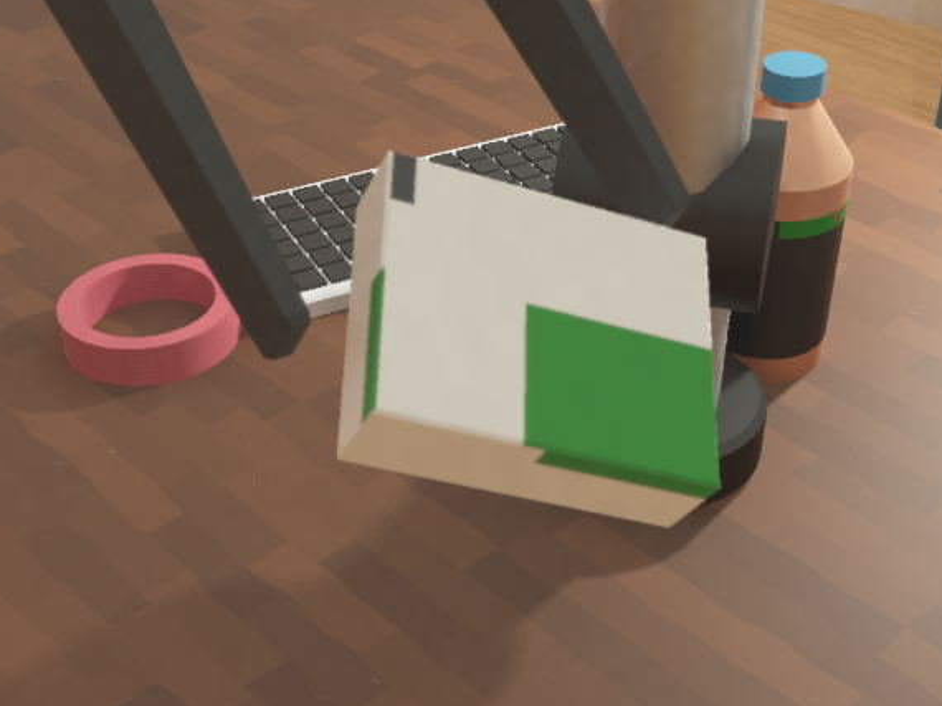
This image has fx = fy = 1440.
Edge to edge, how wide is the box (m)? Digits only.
0.077
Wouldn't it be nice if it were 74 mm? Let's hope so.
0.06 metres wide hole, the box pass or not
no
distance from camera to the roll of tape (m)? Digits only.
0.76
